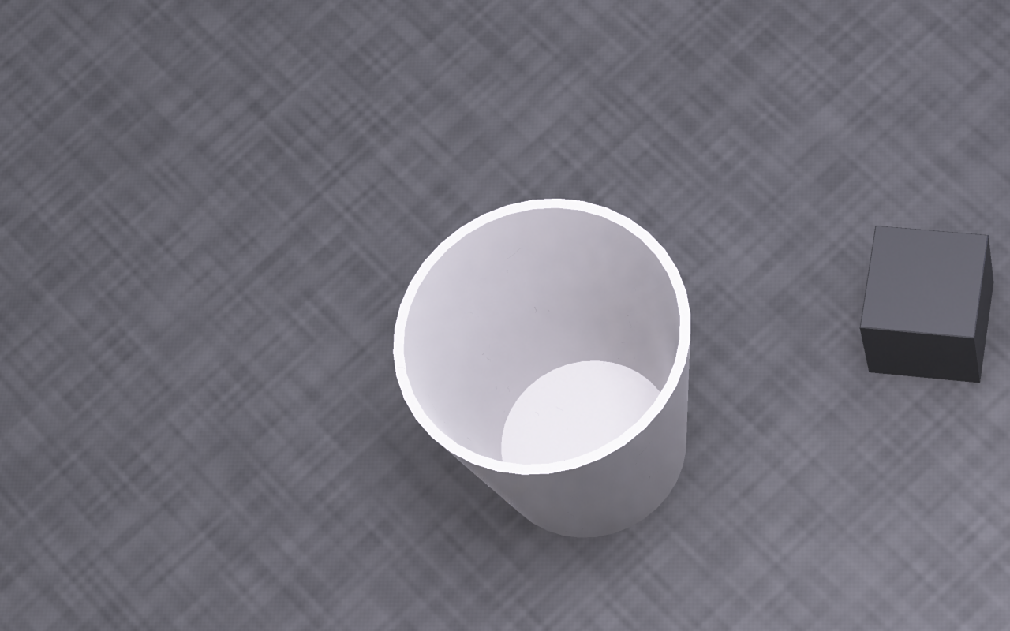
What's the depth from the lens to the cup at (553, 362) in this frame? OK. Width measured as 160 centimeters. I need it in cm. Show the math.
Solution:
160 centimeters can't be right, so I'll go by the picture.
Actual size ≈ 8.6 cm
Opposite edges: (394, 361), (688, 372)
Apparent size = sqrt((688 - 394)^2 + (372 - 361)^2) = 294 px
Focal length ≈ 3080 px
Distance = focal length * actual size / apparent size = 3080 * 8.6 / 294 = 90.1 cm
